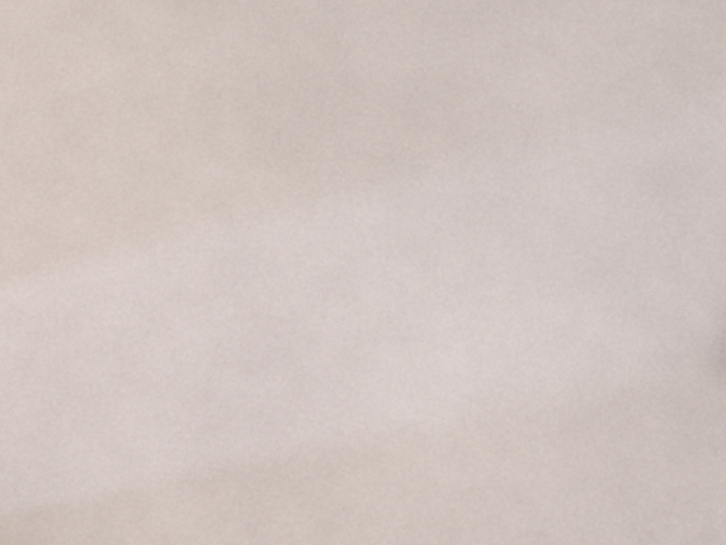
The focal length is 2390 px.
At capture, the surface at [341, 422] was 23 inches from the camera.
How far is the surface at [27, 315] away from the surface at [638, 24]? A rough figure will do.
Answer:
7 inches
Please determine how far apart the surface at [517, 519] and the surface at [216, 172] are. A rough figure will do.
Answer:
5 inches
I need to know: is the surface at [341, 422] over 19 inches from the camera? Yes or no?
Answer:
Yes
